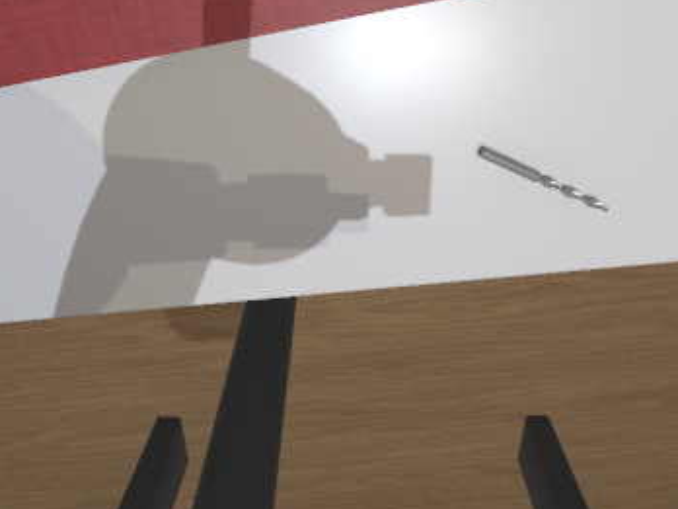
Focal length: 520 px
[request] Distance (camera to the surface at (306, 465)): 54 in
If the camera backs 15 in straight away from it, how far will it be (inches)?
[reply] 69 in.
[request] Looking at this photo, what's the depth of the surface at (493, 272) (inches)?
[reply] 9.1 in.
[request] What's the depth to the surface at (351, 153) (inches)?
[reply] 8 in.
